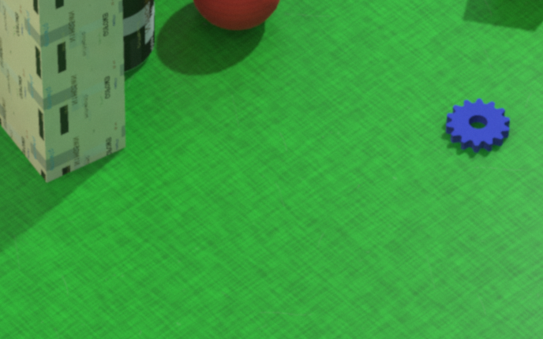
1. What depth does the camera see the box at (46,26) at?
2.49 m
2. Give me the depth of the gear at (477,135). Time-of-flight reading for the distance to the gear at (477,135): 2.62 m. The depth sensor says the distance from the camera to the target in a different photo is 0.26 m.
2.62 m
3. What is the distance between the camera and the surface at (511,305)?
2.53 m
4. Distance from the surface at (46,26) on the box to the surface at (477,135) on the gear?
0.31 m
